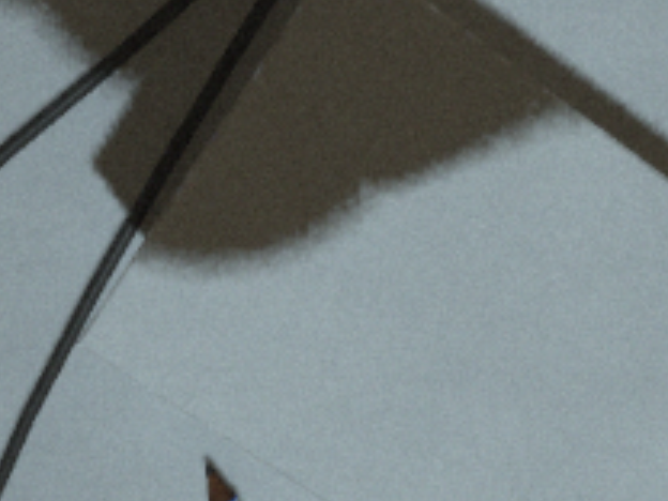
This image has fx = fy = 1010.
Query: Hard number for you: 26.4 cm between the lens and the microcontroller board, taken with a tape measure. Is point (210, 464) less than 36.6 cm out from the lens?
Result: Yes.
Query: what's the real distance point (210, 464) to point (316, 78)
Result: The vector from point (210, 464) to point (316, 78) has a length of 14.9 cm.
